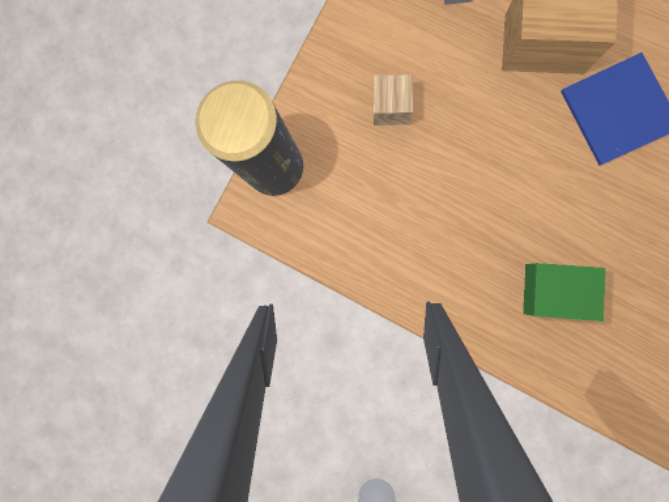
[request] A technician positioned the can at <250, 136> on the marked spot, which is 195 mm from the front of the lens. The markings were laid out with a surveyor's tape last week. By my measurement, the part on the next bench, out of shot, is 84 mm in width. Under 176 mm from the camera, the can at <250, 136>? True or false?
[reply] False
